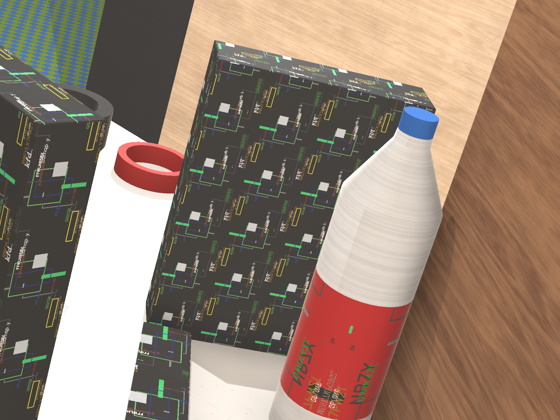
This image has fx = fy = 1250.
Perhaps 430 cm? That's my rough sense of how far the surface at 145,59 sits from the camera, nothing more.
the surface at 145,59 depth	319.6 cm
